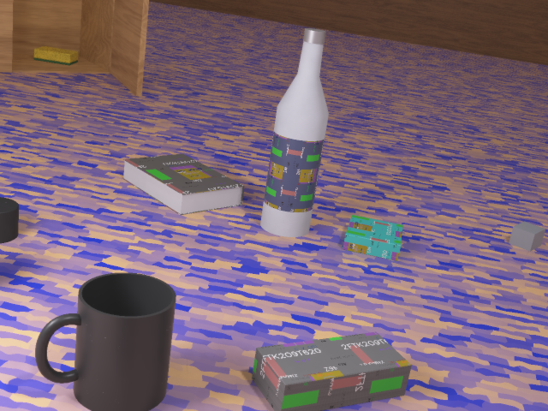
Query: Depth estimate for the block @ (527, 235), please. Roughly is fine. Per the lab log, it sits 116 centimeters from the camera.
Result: 116 centimeters
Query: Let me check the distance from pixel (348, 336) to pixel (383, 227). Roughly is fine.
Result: 38 centimeters
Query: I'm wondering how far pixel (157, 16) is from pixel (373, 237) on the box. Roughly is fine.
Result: 272 centimeters
